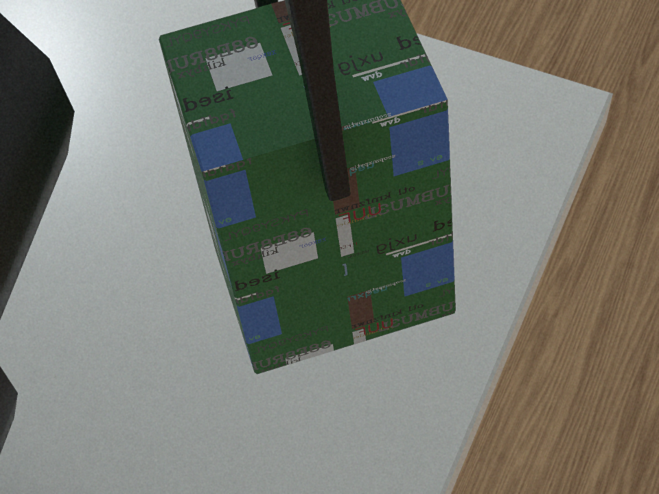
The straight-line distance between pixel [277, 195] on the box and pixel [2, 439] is 18.6 centimeters.
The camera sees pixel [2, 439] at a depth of 58 centimeters.
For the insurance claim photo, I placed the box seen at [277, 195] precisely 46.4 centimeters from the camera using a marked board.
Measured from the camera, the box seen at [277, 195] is 46.4 centimeters away.
